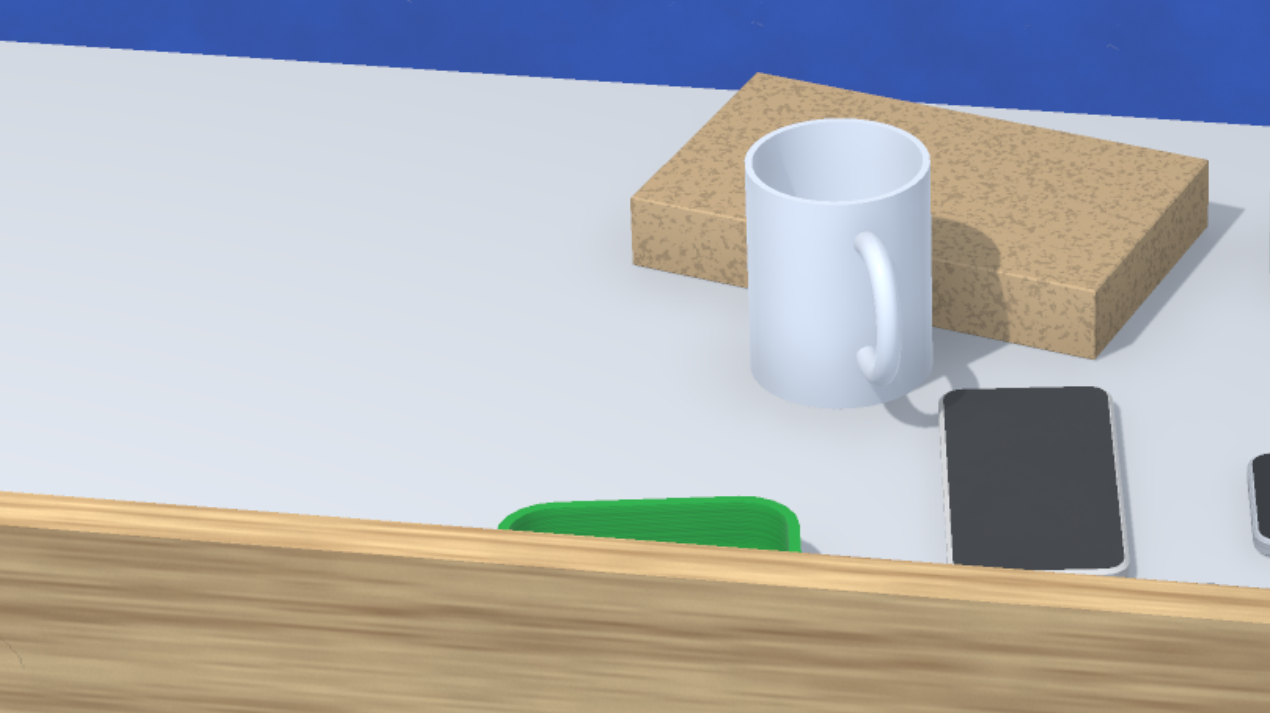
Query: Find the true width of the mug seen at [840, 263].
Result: 7 centimetres
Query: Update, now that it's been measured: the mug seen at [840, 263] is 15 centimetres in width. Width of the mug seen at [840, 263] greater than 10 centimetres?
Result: yes
